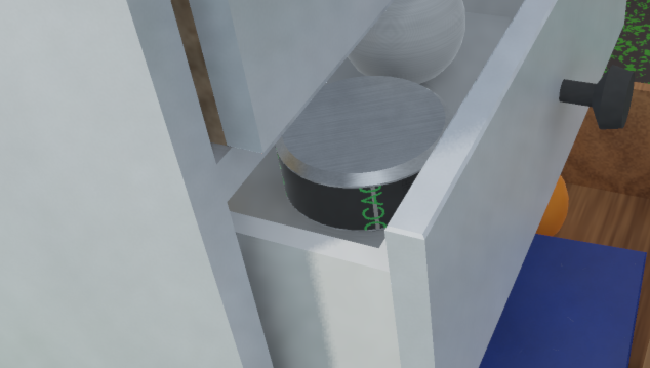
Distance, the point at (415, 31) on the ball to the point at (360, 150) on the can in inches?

3.3

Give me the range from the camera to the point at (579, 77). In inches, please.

15.4

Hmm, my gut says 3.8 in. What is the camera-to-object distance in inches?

15.4

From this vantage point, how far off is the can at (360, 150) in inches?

14.6

